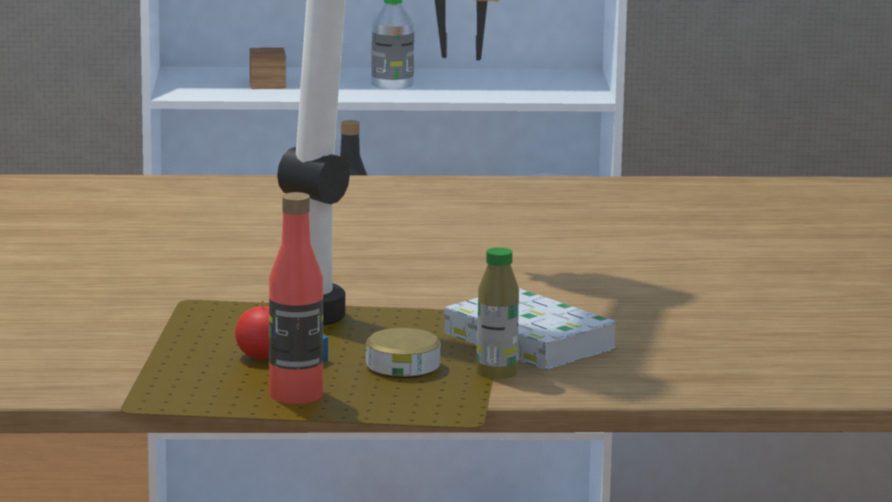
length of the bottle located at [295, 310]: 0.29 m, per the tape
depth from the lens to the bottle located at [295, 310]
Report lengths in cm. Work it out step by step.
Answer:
True size = 29.0 cm, as given
Edges: (296, 192), (296, 403)
Apparent size = 403 - 192 = 211 px
Focal length: about 2810 px
Distance from the camera = focal length * true size / apparent size = 2810 * 29.0 / 211 = 386.2 cm
